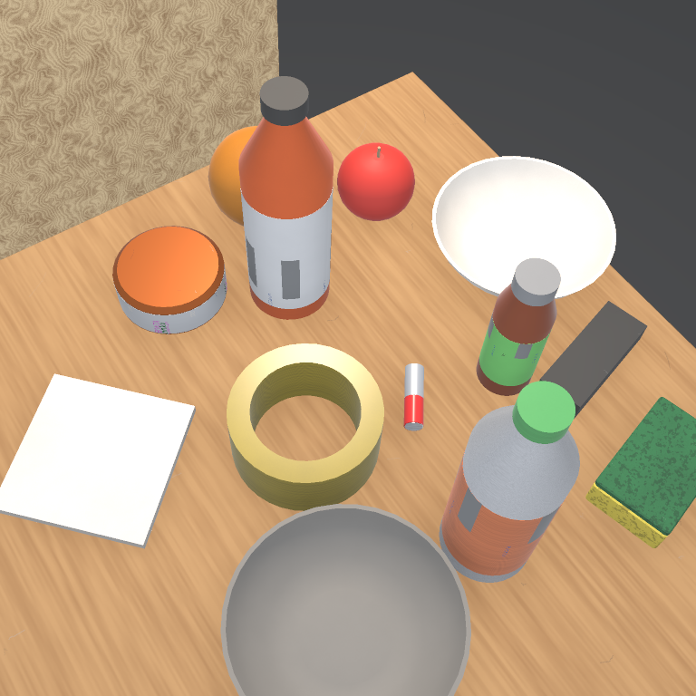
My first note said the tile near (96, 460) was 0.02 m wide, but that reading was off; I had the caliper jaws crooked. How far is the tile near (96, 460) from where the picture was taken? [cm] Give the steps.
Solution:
Actual size ≈ 11.0 cm
Edges: (23, 441), (171, 477)
Size in the image = √((171 − 23)² + (477 − 441)²) = 152 px
Focal length ≈ 910 px
Distance = focal length × actual size / size in the image = 910 × 11.0 / 152 = 65.9 cm
